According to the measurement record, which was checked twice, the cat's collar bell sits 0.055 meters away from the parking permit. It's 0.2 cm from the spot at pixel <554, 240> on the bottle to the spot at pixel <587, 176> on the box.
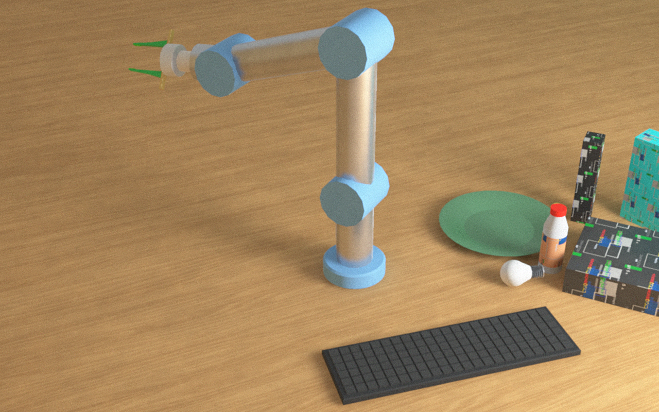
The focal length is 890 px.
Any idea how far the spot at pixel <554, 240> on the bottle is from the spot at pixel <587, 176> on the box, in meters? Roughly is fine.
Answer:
I think there's been a mix-up: it looks like 0.2 meters, not 0.2 cm.
